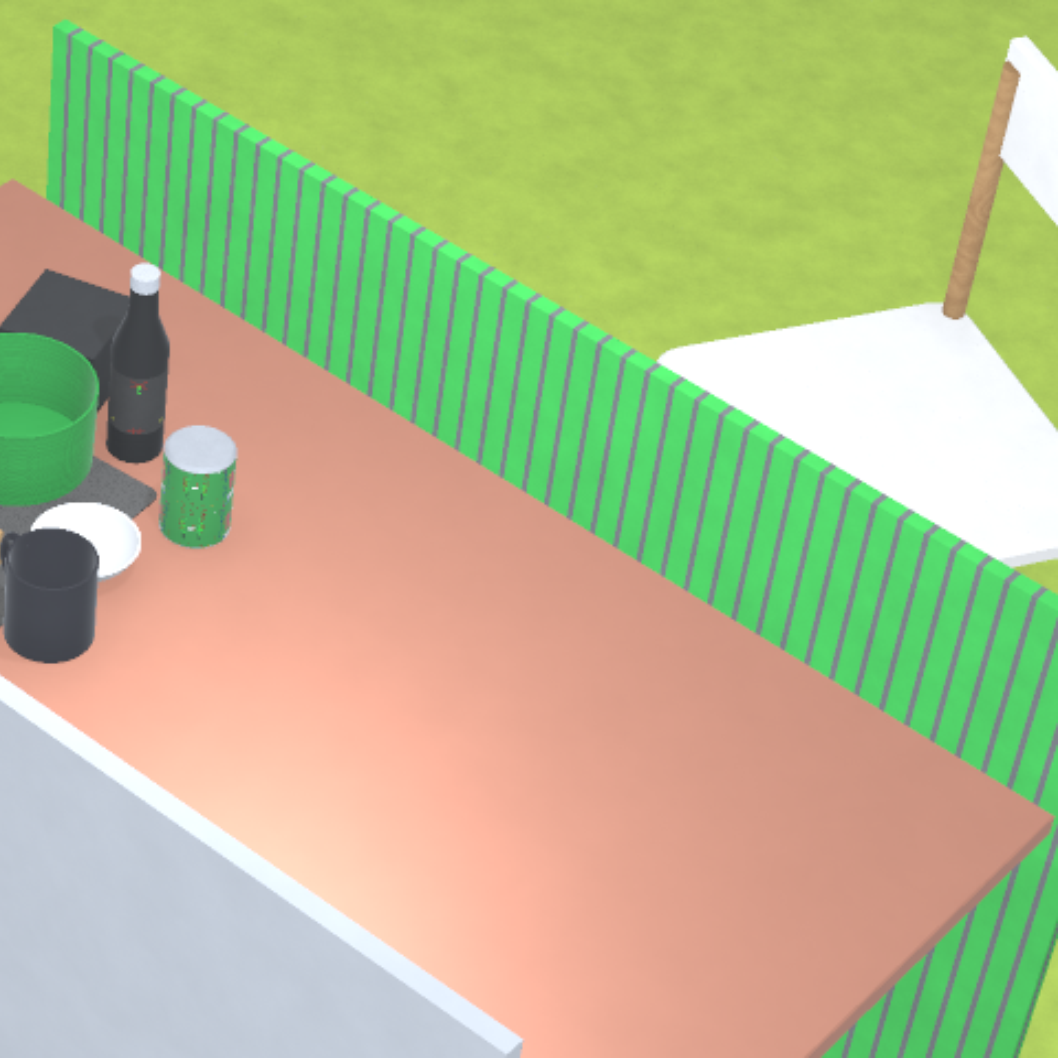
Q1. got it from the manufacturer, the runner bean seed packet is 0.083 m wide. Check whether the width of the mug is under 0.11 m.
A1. Yes

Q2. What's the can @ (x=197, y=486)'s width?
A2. Approx. 0.07 m

